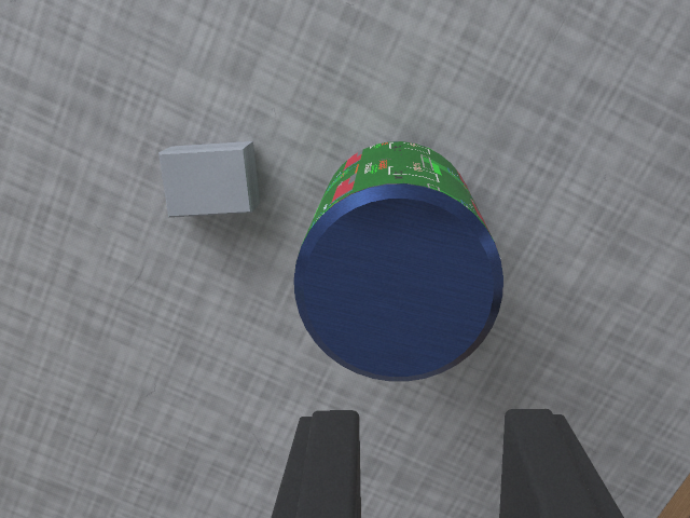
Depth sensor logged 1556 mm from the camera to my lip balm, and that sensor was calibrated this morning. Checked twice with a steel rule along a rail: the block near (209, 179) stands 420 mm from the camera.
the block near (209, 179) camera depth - 420 mm
